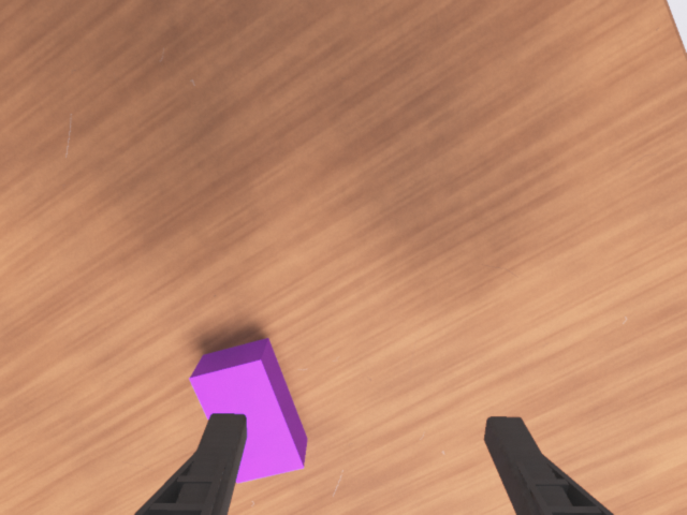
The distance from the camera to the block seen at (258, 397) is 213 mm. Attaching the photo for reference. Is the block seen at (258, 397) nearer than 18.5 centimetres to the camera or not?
No.
